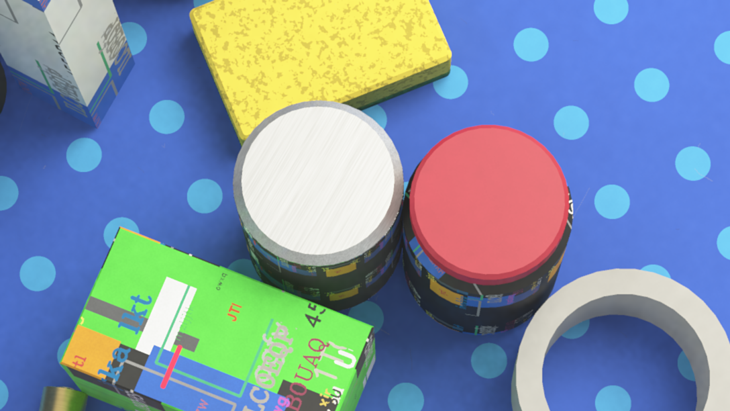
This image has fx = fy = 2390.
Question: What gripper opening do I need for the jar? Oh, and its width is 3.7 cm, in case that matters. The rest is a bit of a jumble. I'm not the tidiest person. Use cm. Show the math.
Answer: Actual size ~ 3.7 cm (from the question)
There's nothing to calculate: the width is 3.7 cm.
